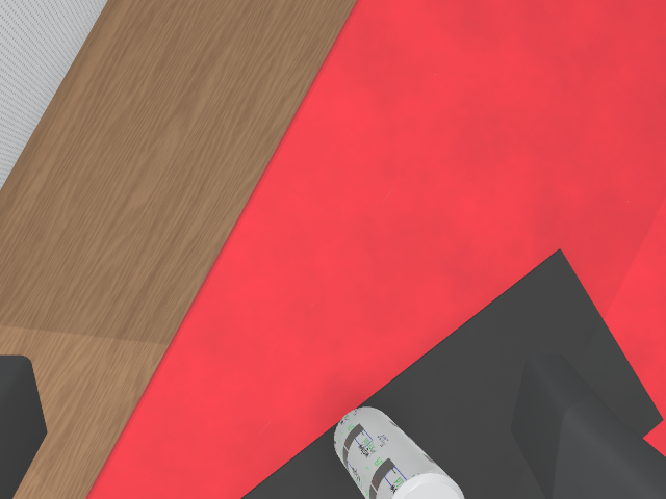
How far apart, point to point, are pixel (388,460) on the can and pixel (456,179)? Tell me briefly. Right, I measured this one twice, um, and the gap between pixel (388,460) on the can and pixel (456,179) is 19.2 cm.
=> According to the information above, 19.2 cm.
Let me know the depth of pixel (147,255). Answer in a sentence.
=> The camera is 80.8 cm from pixel (147,255).
